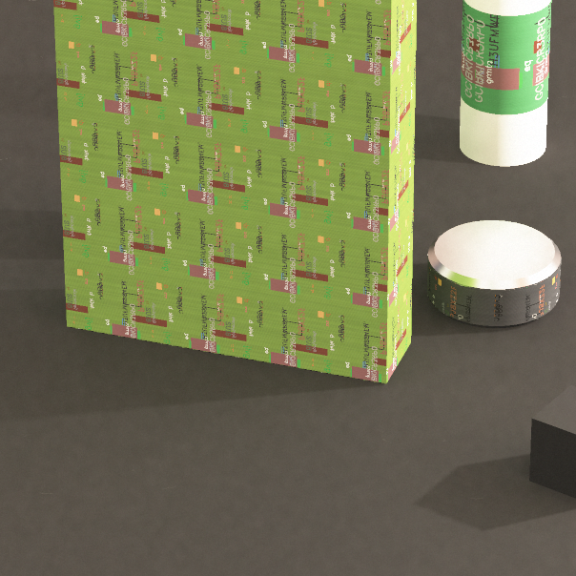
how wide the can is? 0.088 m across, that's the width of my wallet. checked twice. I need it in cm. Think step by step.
Distance ≈ 216.8 cm
Opposite edges: (427, 274), (560, 274)
Apparent size = 560 - 427 = 133 px
Focal length ≈ 3430 px
Physical size = distance × apparent size / focal length = 216.8 × 133 / 3430 = 8.4 cm
